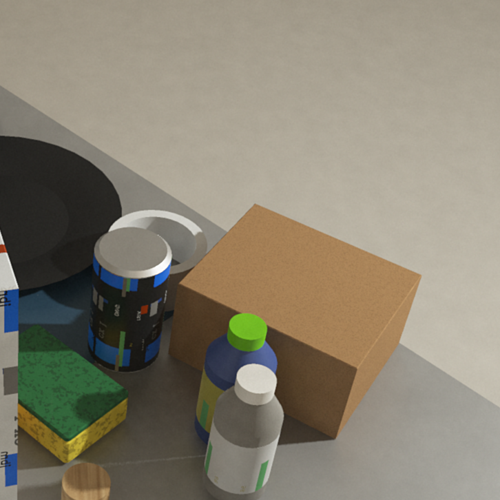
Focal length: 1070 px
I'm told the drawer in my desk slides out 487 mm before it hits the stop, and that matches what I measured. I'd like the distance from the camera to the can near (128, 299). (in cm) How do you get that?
Physical size ≈ 13.1 cm
Opposite edges: (124, 371), (134, 227)
Size in the image = √((134 - 124)² + (371 - 227)²) = 144 px
Distance from the camera = focal length × physical size / size in the image = 1070 × 13.1 / 144 = 97.3 cm
